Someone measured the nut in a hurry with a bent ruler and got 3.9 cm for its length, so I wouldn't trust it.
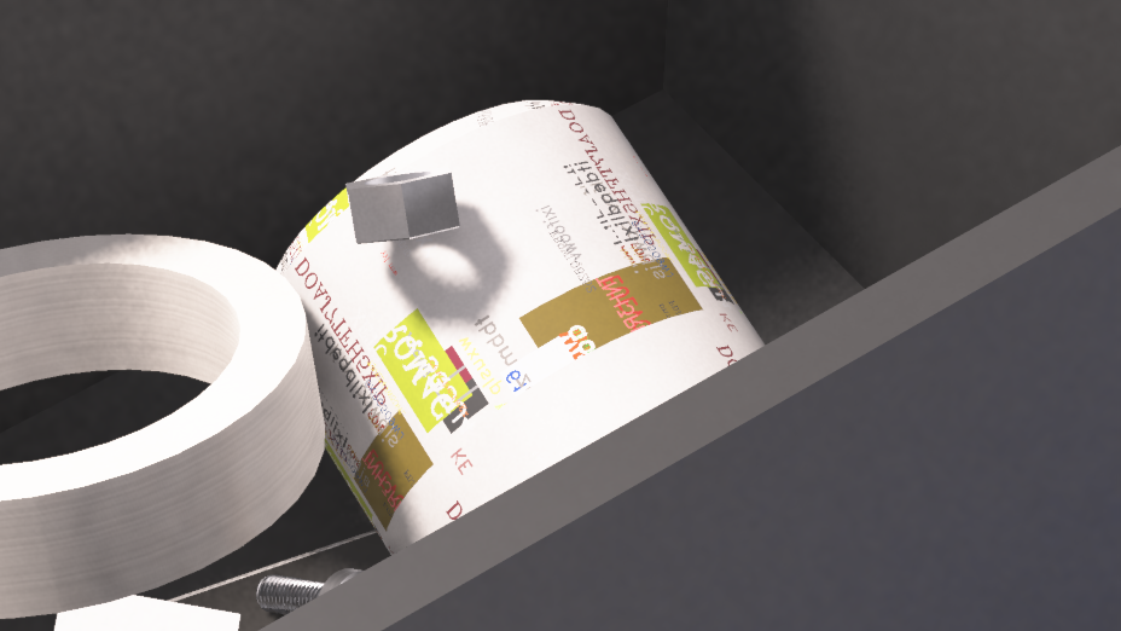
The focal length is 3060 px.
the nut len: 1.9 cm.
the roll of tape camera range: 52.9 cm.
